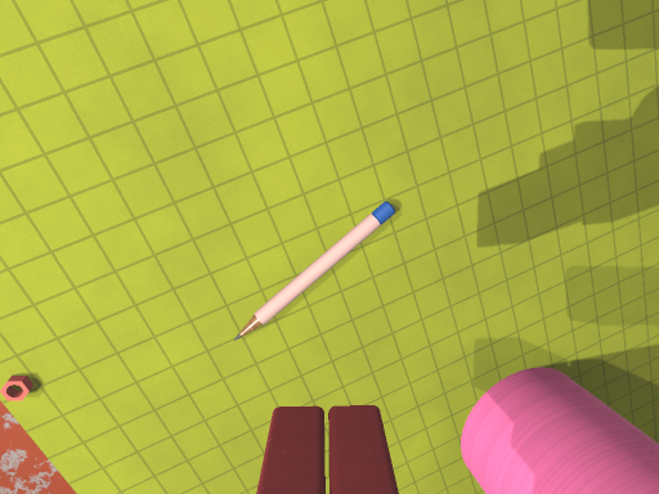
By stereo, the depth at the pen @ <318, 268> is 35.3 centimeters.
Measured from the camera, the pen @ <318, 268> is 35.3 centimeters away.
